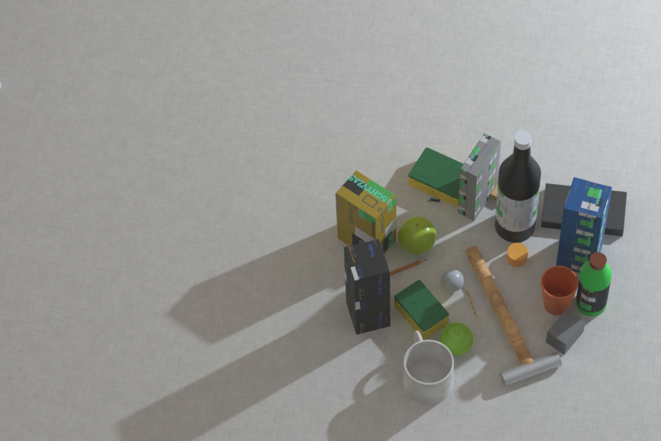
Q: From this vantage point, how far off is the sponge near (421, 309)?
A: 12.4 feet
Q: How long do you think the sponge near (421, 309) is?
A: 0.3 feet
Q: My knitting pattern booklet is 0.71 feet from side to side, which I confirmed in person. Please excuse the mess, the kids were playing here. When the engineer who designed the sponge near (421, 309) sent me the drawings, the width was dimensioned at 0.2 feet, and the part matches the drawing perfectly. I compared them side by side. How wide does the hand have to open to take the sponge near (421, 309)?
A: 0.2 feet
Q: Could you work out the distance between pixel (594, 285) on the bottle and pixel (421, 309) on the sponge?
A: 1 foot
